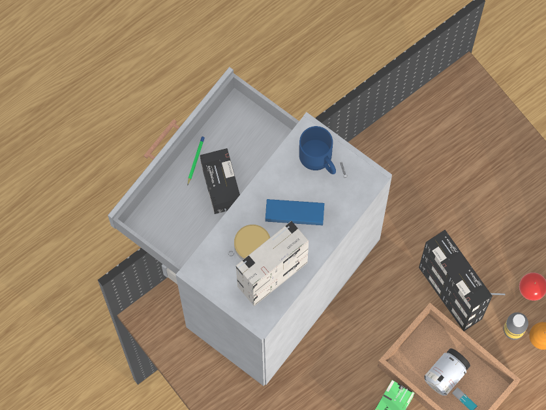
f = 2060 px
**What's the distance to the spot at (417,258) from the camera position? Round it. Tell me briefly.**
Looks like 5.4 metres.

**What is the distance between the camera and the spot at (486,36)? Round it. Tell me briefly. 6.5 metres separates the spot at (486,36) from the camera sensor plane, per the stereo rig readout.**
6.5 metres, going by the figure you gave.

